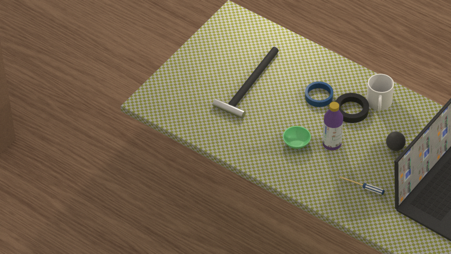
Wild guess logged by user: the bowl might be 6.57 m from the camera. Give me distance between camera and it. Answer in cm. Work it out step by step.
Real size ≈ 8.9 cm
Edge pixels: (283, 137), (310, 137)
Size in pixels = 310 - 283 = 27 px
Focal length ≈ 1620 px
Depth = focal length × real size / size in pixels = 1620 × 8.9 / 27 = 534.0 cm
